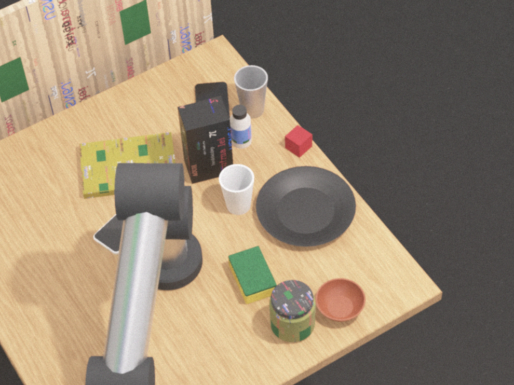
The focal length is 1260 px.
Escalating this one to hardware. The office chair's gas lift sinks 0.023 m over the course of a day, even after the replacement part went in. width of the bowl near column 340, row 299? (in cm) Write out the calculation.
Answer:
Distance ≈ 240.6 cm
Edge pixels: (315, 299), (365, 299)
Size in the image = 365 - 315 = 50 px
Physical size = distance · size in the image / focal length = 240.6 · 50 / 1260 = 9.5 cm
